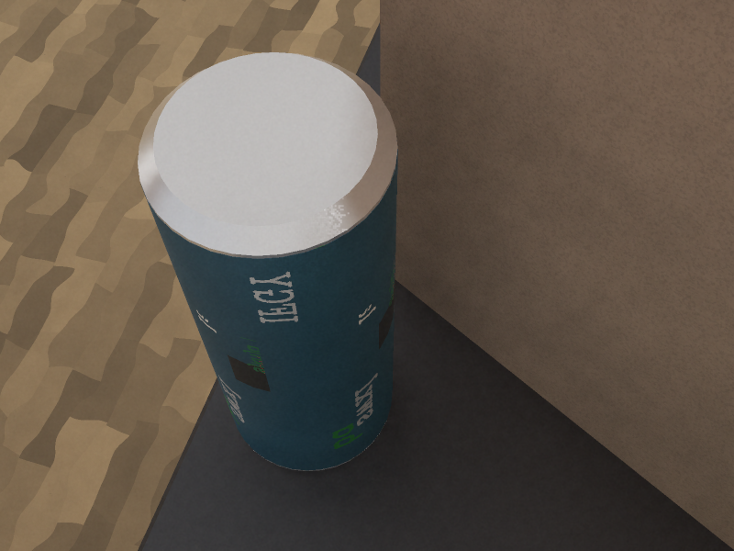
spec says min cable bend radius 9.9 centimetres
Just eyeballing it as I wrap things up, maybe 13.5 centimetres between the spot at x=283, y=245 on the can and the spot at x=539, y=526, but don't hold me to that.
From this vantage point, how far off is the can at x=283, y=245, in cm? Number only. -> 16.3
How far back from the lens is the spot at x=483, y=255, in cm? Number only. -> 25.3
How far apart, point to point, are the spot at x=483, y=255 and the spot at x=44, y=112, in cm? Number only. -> 108
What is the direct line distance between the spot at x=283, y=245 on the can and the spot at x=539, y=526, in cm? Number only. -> 14.8
